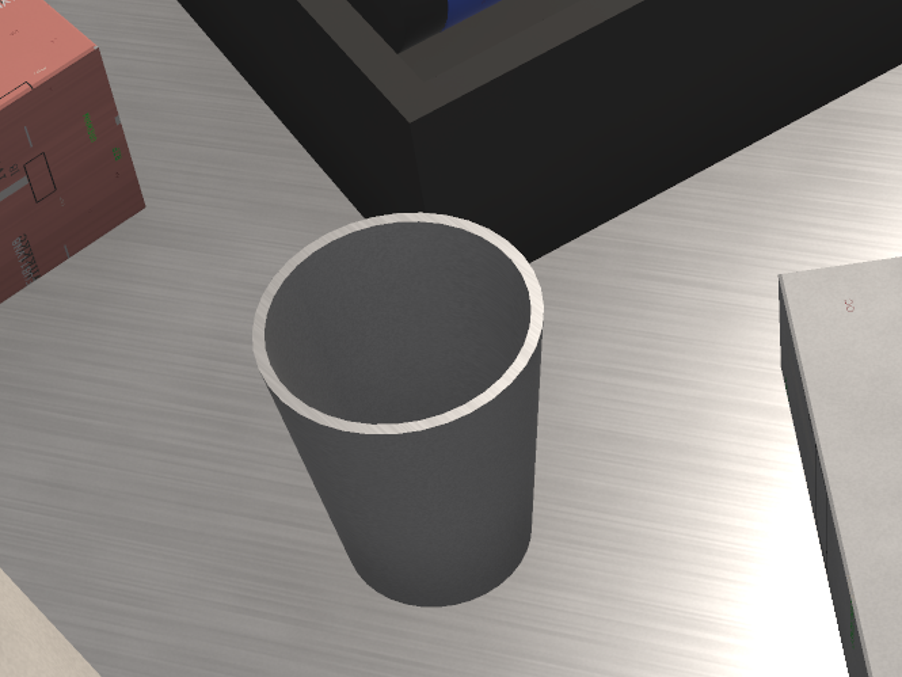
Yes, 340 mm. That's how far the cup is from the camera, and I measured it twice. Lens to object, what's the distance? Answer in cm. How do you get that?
Depth = 34.0 cm (given)
There's nothing to calculate: the depth is 34.0 cm.
